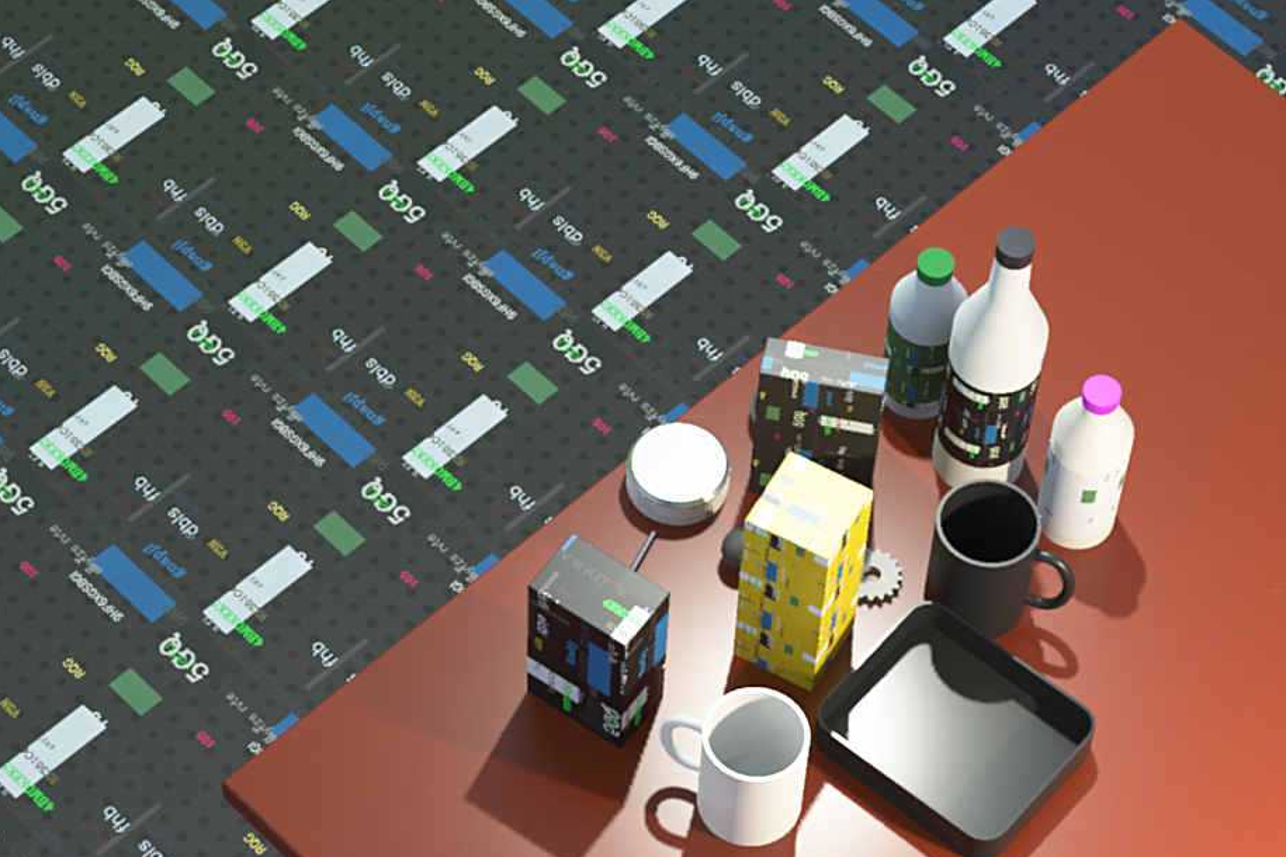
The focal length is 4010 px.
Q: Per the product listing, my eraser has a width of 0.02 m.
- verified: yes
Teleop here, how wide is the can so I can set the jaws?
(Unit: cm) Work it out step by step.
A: Distance ≈ 330.5 cm
Edges: (627, 474), (728, 474)
Size in the image = 728 - 627 = 101 px
Physical size = distance × size in the image / focal length = 330.5 × 101 / 4010 = 8.3 cm
